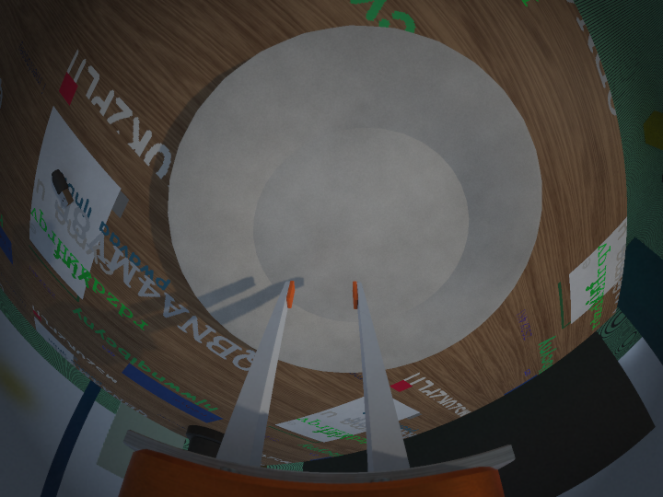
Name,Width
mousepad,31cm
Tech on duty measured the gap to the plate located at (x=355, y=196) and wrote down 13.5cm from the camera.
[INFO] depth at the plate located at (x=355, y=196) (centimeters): 13.5
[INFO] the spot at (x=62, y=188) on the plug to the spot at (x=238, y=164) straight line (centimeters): 15.8
